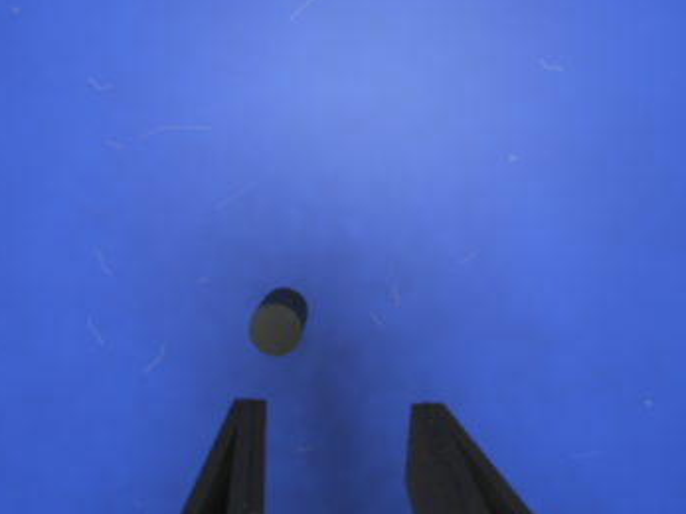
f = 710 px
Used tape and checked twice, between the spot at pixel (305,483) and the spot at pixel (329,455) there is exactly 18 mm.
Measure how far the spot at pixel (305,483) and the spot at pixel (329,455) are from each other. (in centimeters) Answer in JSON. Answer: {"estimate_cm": 1.8}
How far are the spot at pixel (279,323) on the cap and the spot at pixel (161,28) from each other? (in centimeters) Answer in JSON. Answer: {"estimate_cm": 14.2}
